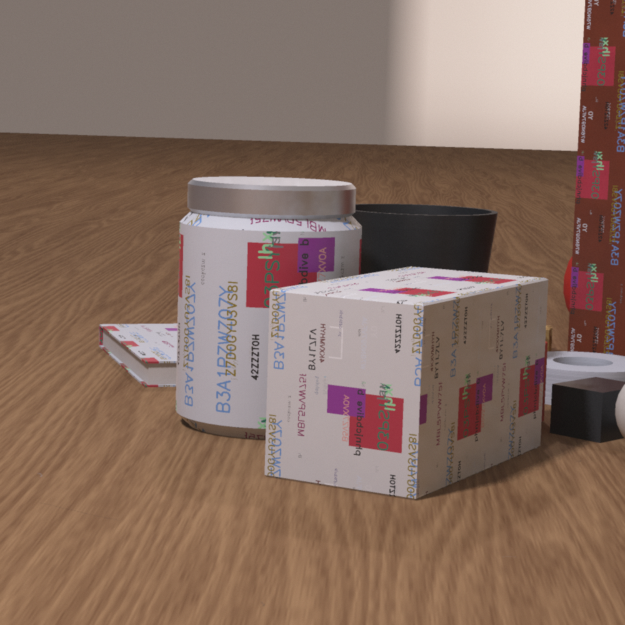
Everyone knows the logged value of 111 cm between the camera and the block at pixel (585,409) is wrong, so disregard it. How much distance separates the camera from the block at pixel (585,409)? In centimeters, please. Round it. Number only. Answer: 80
